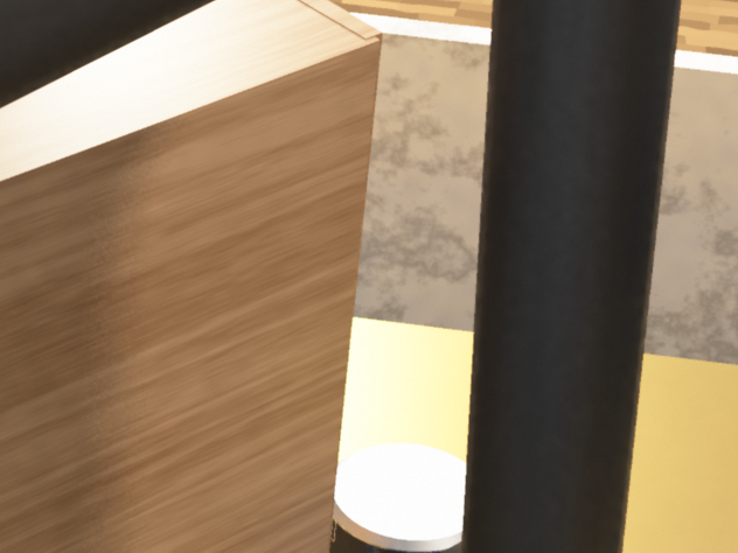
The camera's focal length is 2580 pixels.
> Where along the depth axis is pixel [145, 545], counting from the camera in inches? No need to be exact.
44 in
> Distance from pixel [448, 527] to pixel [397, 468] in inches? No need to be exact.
2 in
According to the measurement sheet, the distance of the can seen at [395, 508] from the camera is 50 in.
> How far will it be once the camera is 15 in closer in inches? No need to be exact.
35 in
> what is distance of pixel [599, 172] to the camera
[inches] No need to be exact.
35 in
